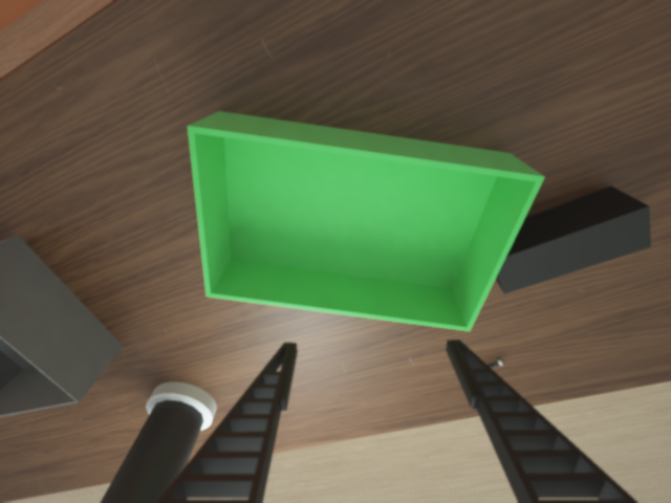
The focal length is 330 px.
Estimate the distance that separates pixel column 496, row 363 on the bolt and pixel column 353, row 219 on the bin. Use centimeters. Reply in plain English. From pixel column 496, row 363 on the bolt to pixel column 353, row 219 on the bin it is 24.8 cm.
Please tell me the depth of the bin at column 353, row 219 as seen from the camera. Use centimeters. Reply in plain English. The camera sees the bin at column 353, row 219 at a depth of 29.4 cm.
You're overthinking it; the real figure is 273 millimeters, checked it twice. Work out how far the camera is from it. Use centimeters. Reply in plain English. The bin at column 353, row 219 is at a depth of 27.3 cm.
